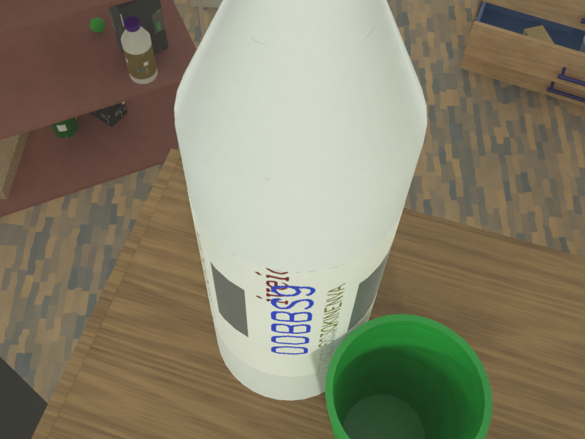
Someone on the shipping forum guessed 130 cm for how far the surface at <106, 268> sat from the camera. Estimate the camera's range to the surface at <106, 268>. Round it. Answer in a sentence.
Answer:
Along the camera's viewing axis, the surface at <106, 268> is 163 cm out.
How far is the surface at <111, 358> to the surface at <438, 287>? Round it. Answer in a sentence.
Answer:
The distance from the surface at <111, 358> to the surface at <438, 287> is 18 cm.
